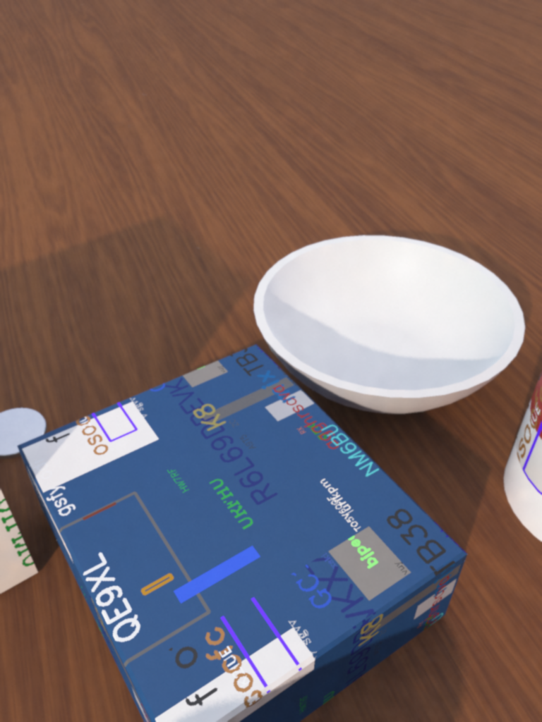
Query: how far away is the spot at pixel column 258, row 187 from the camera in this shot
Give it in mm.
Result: 333 millimeters.
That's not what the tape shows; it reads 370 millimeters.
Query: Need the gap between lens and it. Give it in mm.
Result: 370 millimeters.
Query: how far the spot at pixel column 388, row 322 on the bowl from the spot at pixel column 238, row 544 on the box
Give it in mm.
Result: 139 millimeters.
